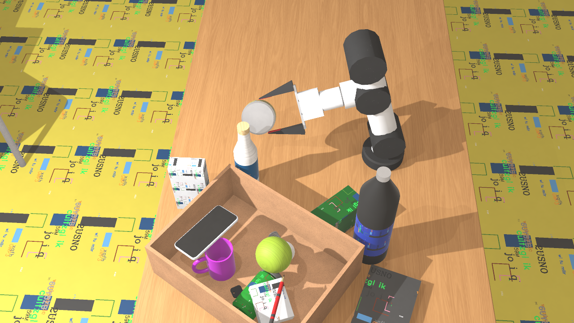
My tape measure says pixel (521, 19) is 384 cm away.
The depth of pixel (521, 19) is 384 cm.
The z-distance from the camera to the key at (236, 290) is 171 cm.
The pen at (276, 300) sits 158 cm from the camera.
